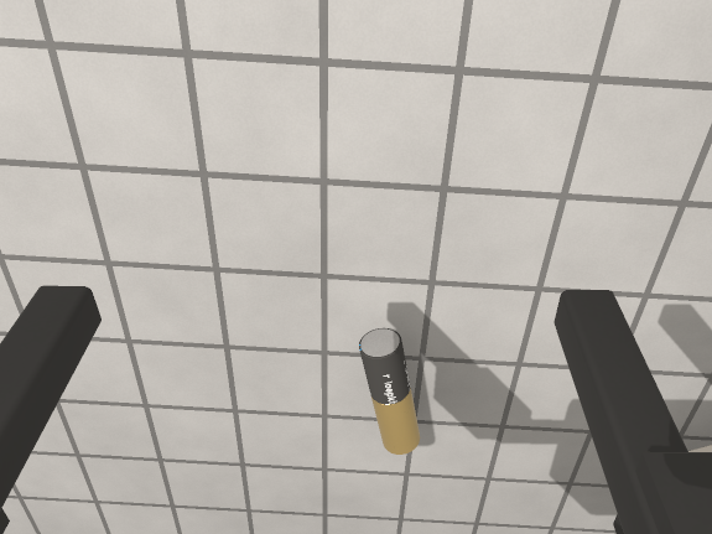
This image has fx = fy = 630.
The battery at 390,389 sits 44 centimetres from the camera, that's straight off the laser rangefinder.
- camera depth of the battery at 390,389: 44 centimetres
